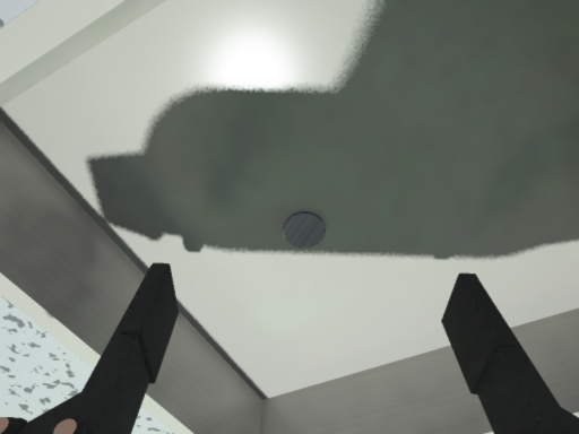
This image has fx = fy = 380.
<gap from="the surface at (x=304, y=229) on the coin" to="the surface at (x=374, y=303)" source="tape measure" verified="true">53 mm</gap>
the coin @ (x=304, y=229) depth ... 148 mm
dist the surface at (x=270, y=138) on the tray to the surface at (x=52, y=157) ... 78 mm
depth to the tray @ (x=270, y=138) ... 130 mm
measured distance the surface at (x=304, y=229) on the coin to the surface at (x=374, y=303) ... 53 mm
